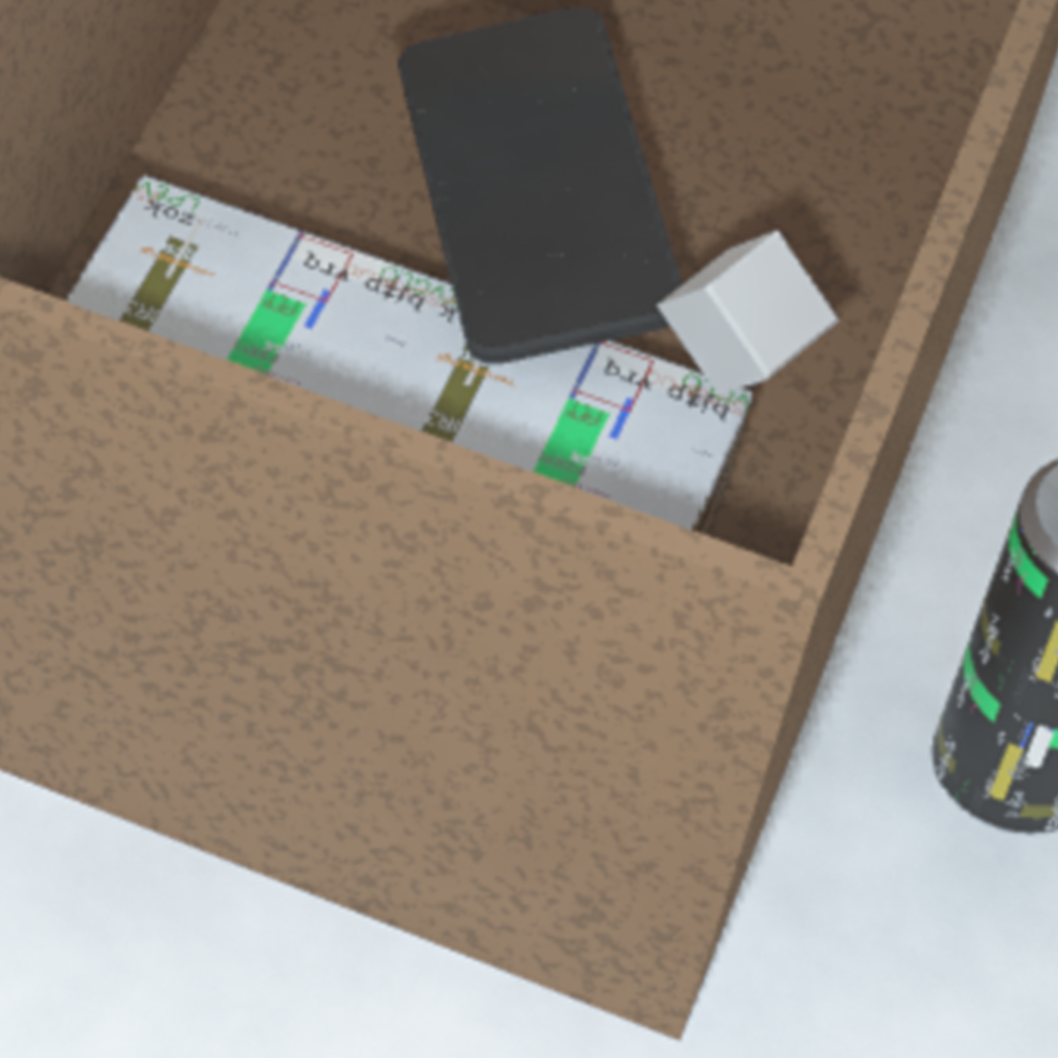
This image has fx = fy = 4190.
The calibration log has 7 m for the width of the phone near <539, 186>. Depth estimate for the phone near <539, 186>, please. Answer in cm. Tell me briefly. The depth is 137 centimetres.
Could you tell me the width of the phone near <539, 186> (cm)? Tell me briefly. That 7 m doesn't fit this picture. I'd estimate 7 centimetres.
